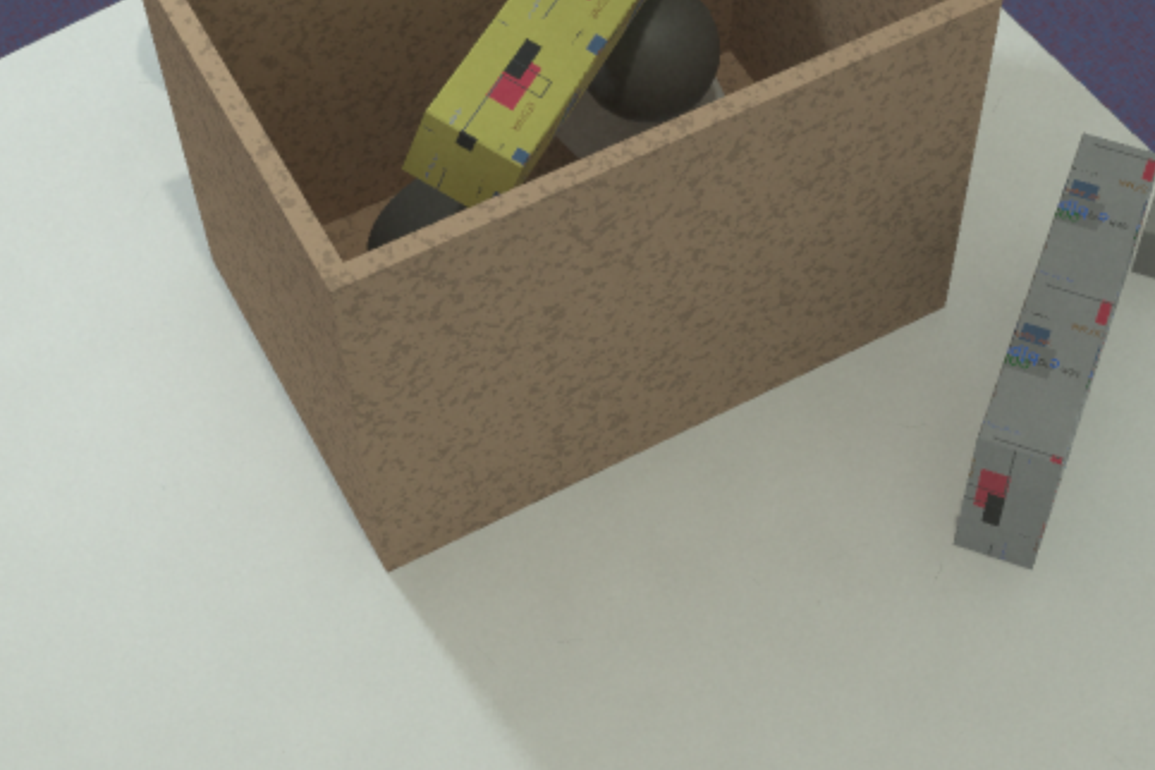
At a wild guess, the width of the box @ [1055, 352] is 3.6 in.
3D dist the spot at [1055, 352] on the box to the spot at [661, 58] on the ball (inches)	8.5
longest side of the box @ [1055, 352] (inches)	7.8
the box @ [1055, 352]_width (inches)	1.5
